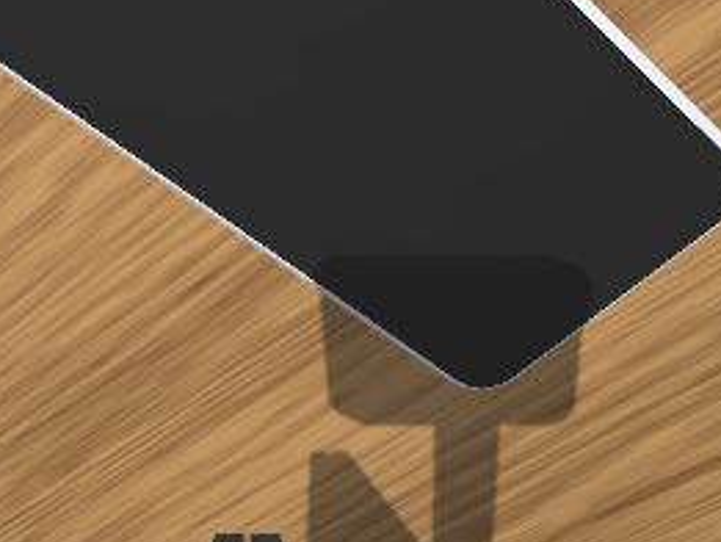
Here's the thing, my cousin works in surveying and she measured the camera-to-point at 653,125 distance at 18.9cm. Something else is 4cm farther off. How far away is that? 22.9cm.
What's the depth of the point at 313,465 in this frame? Around 24.5cm.
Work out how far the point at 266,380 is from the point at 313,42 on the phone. Around 8.6cm.
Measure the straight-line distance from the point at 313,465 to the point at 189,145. Around 9.9cm.
